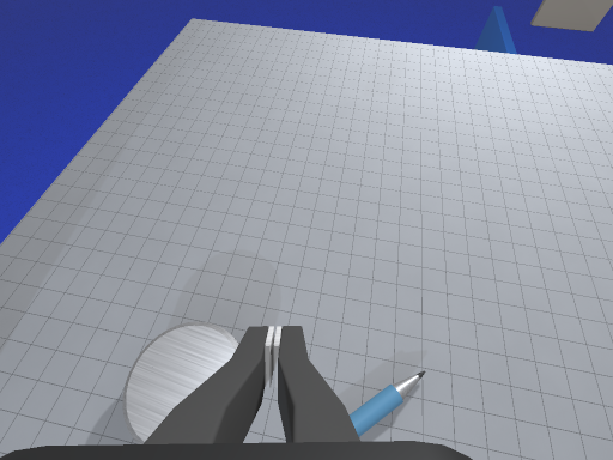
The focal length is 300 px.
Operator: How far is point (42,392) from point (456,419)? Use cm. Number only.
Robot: 31.9
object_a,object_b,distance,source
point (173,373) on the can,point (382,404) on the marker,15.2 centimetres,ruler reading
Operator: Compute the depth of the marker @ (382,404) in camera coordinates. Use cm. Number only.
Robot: 22.2
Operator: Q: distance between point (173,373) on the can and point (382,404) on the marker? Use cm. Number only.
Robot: 15.2
